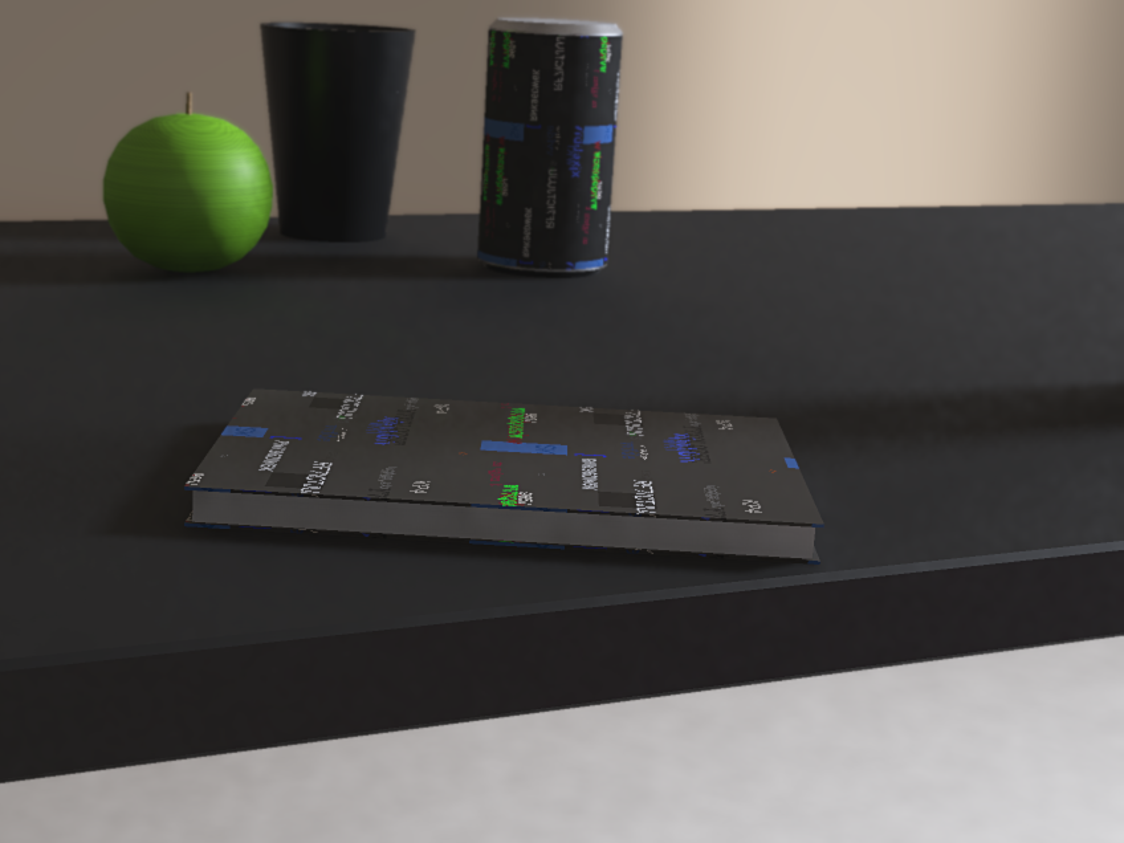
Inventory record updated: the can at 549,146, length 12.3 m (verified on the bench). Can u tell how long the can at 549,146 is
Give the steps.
12.3 m can't be right, so I'll go by the picture.
Depth ≈ 90.1 cm
Opposite edges: (541, 277), (556, 19)
Span in the image = sqrt((556 - 541)^2 + (277 - 19)^2) = 258 px
Focal length ≈ 1870 px
True span = depth * span in the image / focal length = 90.1 * 258 / 1870 = 12.4 cm
